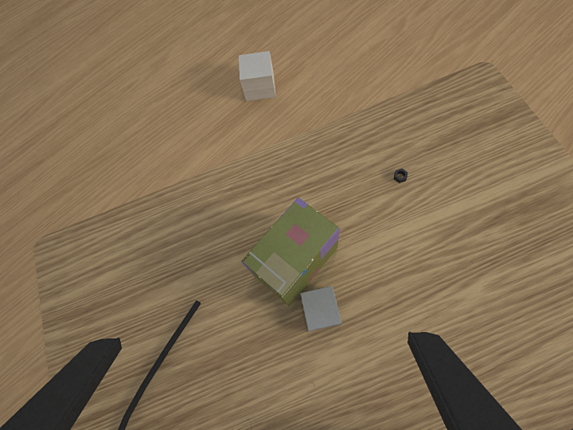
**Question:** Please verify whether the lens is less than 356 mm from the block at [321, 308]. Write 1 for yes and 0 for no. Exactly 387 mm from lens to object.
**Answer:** 0

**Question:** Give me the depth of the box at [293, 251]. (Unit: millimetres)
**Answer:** around 354 mm

